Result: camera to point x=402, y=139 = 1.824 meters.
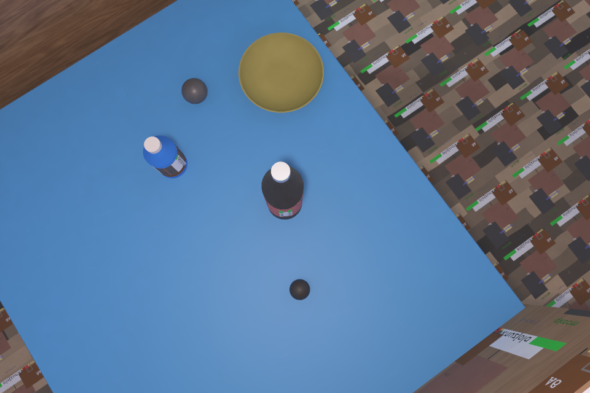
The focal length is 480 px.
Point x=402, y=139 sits 1.824 meters from the camera.
